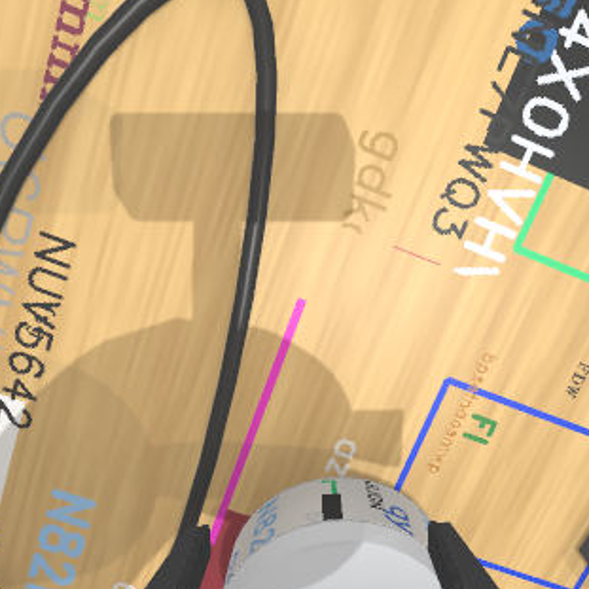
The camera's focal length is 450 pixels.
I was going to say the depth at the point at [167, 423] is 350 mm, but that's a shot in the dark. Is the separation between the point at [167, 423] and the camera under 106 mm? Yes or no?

No.

